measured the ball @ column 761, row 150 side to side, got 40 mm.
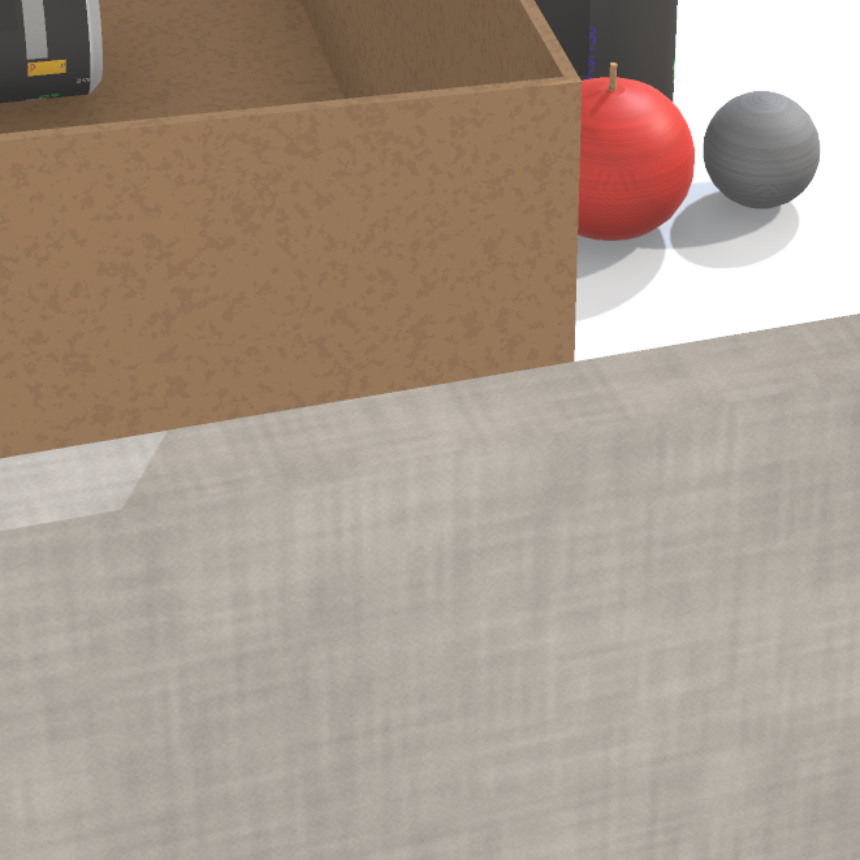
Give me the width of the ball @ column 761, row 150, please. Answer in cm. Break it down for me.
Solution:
Physical size ≈ 4.0 cm (from the question)
So the width is 4.0 cm.
